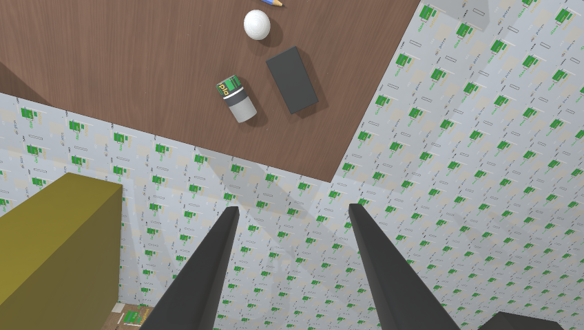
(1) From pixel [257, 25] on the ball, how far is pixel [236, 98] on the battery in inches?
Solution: around 3.8 in
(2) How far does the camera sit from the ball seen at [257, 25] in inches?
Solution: around 11.9 in
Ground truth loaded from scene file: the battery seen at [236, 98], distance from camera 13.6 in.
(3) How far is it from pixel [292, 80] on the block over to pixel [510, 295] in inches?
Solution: around 92.1 in
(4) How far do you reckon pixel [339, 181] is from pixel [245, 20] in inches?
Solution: around 37.9 in
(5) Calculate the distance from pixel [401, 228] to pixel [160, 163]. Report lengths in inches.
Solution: around 50.5 in
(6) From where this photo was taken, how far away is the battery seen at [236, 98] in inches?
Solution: 13.6 in
